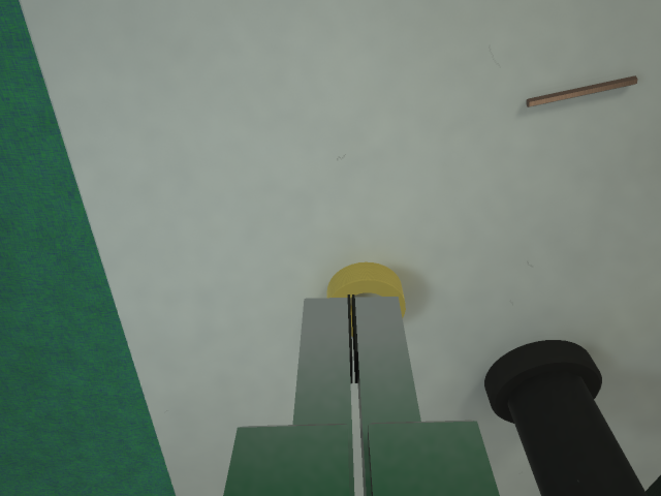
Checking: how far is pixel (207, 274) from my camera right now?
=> 30.4cm
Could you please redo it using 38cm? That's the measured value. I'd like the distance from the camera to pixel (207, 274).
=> 38cm
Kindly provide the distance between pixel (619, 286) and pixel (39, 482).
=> 250.7cm
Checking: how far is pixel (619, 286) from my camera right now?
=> 39cm
